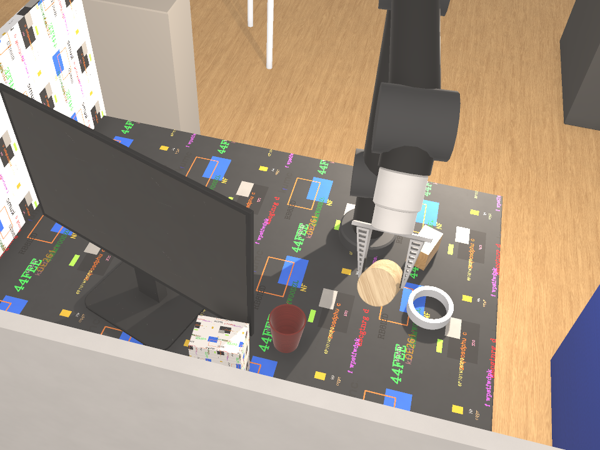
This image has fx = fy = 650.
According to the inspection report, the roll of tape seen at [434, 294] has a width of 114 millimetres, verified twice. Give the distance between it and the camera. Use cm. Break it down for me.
Physical size = 11.4 cm (from the question)
Edges: (408, 299), (450, 315)
Size in the image = sqrt((450 - 408)^2 + (315 - 299)^2) = 45 px
Distance = focal length * physical size / size in the image = 650 * 11.4 / 45 = 164.7 cm
